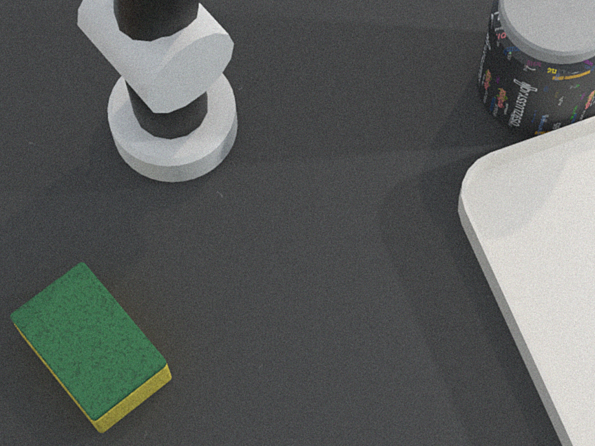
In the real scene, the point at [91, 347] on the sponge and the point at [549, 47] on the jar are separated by 36.1 centimetres, point to point.
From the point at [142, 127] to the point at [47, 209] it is 9.2 centimetres.
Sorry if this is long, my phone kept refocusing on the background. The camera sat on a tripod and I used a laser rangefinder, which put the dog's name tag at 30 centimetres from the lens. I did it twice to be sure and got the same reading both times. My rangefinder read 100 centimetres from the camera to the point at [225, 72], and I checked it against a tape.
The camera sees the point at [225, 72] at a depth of 100 centimetres.
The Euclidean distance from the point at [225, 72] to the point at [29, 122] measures 14.4 centimetres.
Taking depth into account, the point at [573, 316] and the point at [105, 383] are 31.1 centimetres apart.
